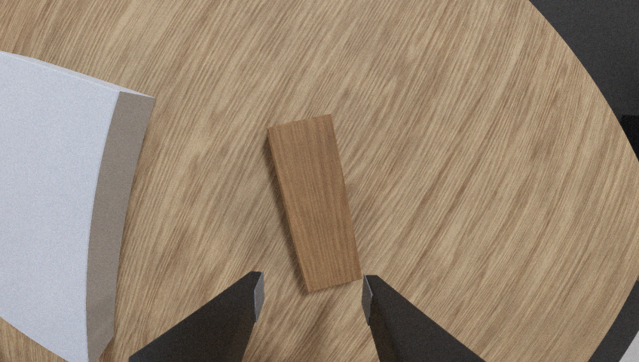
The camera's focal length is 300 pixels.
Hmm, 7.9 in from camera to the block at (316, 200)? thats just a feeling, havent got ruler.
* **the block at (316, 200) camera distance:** 7 in
